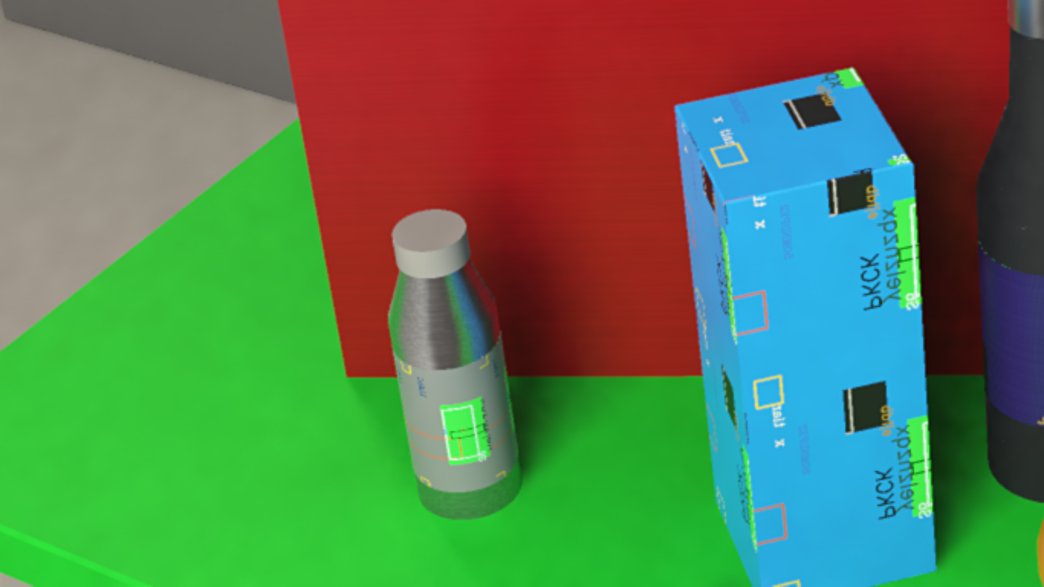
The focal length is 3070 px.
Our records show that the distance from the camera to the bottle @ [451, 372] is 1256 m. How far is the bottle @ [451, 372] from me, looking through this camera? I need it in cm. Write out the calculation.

1256 m can't be right, so I'll go by the picture.
Physical size ≈ 4.4 cm
Endpoints: (398, 373), (503, 356)
Size in pixels = √((503 - 398)² + (373 - 356)²) = 106 px
Depth = focal length · physical size / size in pixels = 3070 · 4.4 / 106 = 127.4 cm
